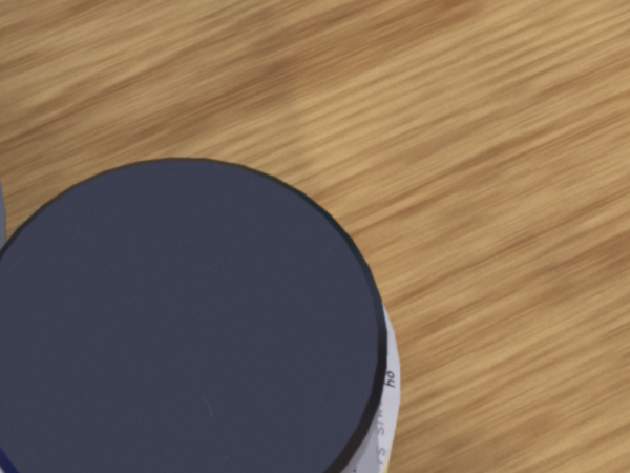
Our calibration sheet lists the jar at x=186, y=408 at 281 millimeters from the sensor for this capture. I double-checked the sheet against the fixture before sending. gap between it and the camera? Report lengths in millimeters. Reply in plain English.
281 millimeters, as you mentioned.
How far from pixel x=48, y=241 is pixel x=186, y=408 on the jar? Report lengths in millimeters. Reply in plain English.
I get 43 millimeters.
